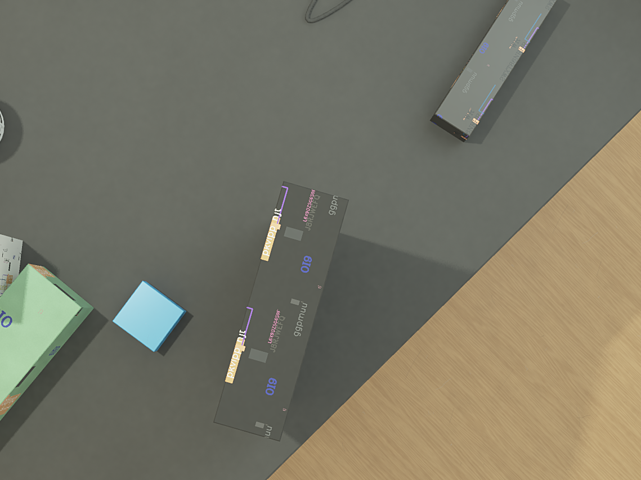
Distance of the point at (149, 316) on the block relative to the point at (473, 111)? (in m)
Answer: 0.397 m
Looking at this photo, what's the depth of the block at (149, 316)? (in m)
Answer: 1.055 m
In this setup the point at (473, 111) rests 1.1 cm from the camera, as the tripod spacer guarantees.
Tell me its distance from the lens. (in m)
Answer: I think there's been a mix-up: it looks like 1.071 m, not 1.1 cm.
